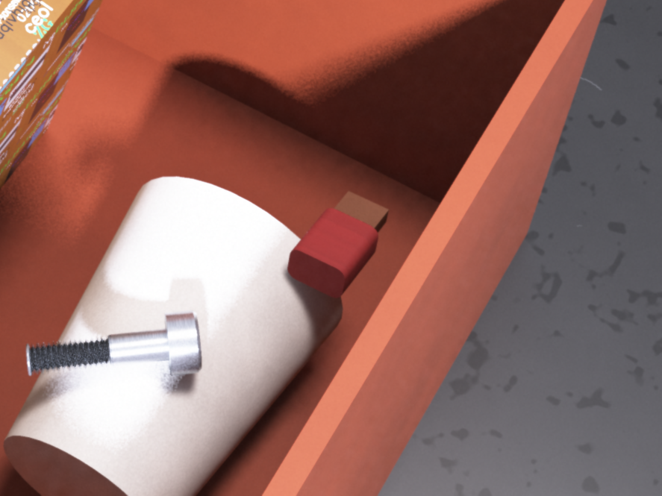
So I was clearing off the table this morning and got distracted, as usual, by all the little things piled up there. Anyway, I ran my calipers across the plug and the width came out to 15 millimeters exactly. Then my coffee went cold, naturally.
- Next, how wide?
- 15 millimeters
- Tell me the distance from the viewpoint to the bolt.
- around 380 millimeters
